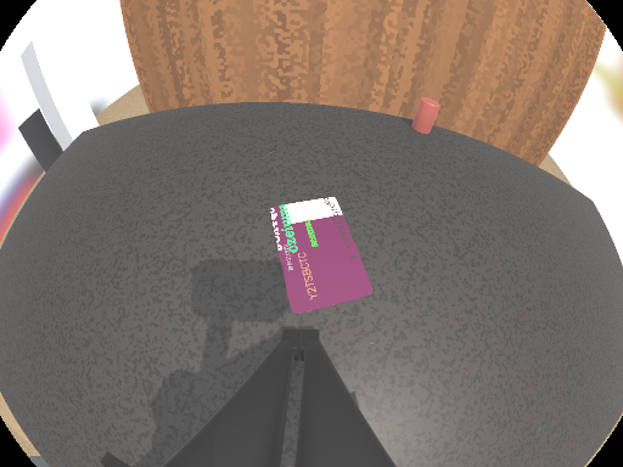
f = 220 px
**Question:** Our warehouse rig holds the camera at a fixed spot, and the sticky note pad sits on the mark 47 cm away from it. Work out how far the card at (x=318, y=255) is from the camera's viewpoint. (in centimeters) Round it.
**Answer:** 15

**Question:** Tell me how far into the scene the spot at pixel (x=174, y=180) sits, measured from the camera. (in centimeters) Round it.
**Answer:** 19

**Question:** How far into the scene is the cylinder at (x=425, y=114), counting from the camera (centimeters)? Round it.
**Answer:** 24

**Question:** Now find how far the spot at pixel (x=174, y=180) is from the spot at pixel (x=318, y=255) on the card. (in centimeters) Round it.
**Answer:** 16

